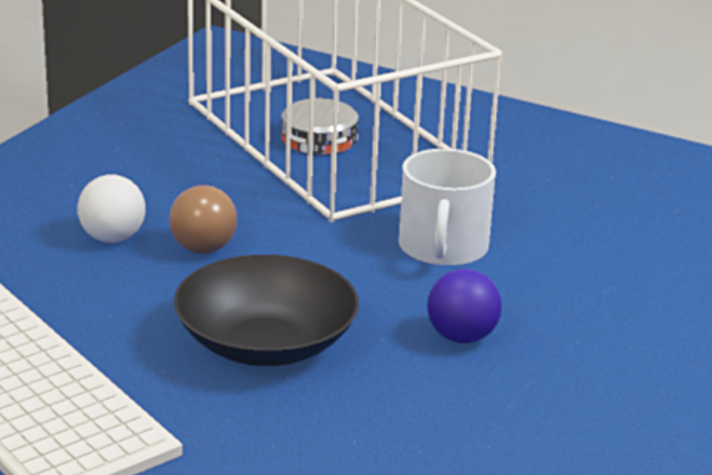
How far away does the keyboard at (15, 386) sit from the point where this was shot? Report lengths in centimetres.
Along the camera's viewing axis, the keyboard at (15, 386) is 137 cm out.
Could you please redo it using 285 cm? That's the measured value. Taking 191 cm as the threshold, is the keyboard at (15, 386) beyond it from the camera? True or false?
True.
